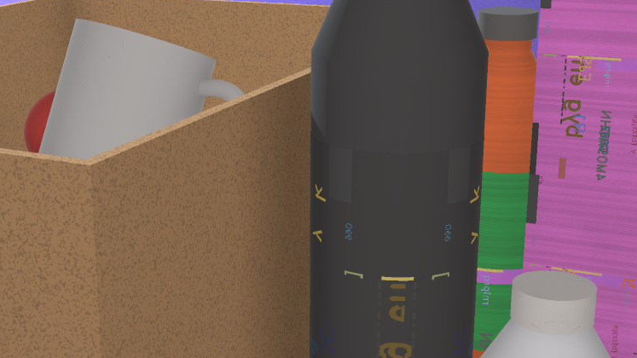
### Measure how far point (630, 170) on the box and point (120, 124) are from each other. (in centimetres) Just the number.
26.8

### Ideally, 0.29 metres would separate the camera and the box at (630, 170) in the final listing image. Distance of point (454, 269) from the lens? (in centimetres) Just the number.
48

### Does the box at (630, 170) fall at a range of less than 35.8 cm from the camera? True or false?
false

